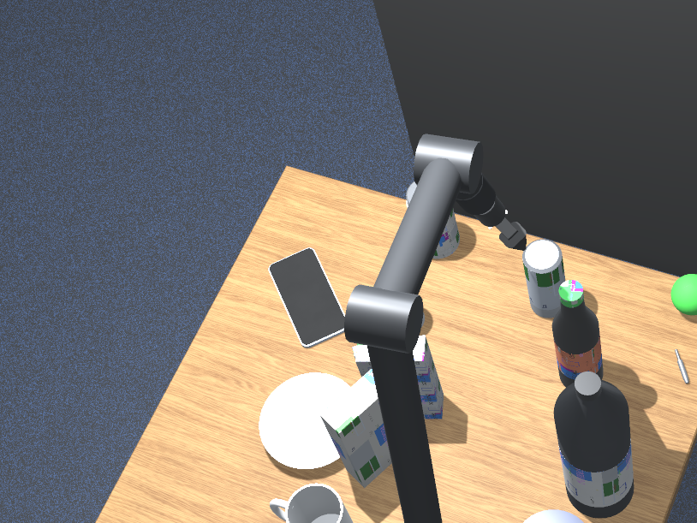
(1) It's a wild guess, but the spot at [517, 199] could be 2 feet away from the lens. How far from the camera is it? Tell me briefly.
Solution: It's roughly 9.3 feet from the lens.
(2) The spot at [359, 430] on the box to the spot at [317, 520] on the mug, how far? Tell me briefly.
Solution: Looks like 0.6 feet.
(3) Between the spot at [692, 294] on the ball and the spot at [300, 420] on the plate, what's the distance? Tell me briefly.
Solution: Somewhere around 1.8 feet.
